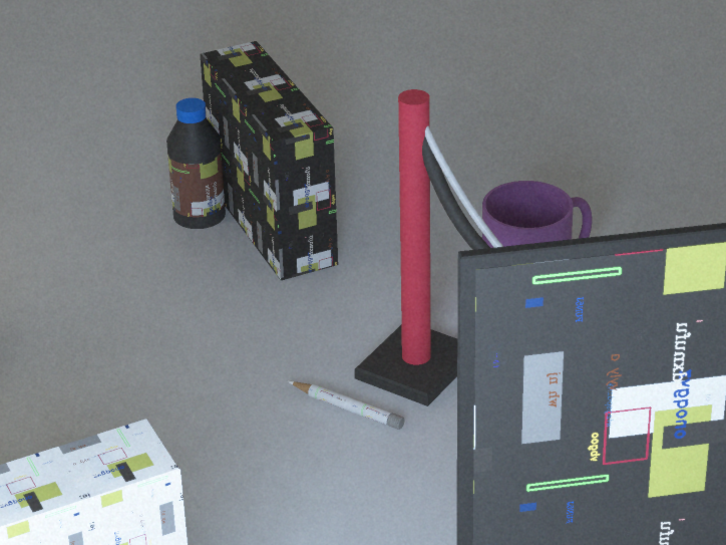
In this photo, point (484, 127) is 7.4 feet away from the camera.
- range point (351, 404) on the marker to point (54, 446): 0.9 feet
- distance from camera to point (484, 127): 7.4 feet
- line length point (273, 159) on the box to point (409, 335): 0.7 feet
